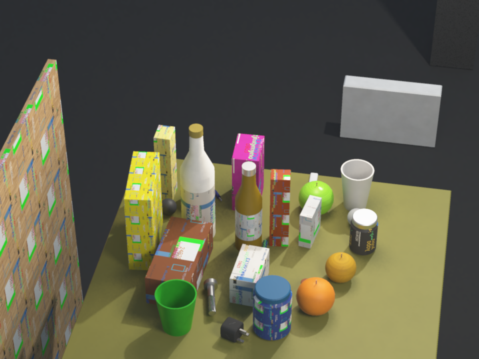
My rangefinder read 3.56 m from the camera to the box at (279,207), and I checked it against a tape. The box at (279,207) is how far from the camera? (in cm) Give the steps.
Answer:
Distance from the camera ≈ 356.0 cm (your figure)
Answer: 356.0 cm
